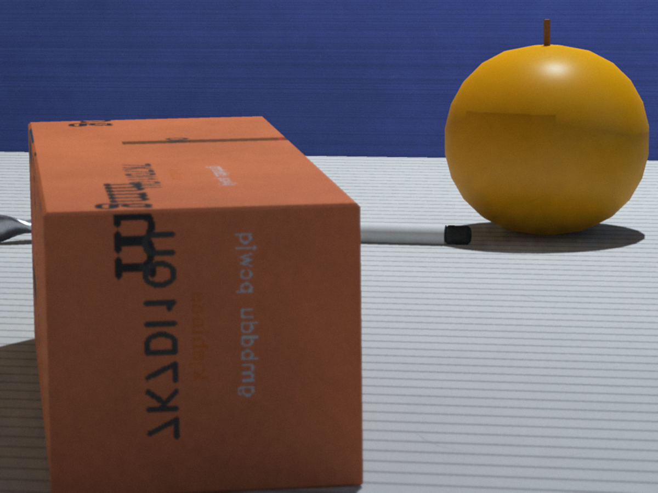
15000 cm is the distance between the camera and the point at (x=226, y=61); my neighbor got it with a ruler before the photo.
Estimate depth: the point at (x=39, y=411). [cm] 66.7 cm
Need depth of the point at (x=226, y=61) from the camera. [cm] Roughly 158.4 cm. The 15000 cm figure must have the wrong number or unit.
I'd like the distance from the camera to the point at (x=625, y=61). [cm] 153.2 cm
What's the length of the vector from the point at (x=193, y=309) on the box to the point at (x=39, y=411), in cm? 11.1 cm
